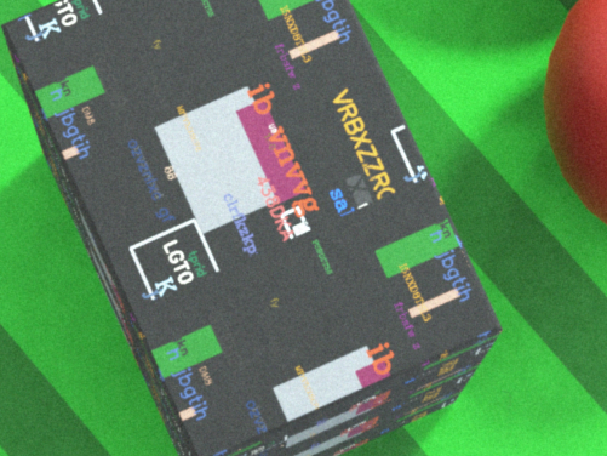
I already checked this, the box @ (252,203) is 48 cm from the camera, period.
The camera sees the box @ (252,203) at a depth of 48 cm.
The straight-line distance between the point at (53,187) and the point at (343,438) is 7.7 cm.
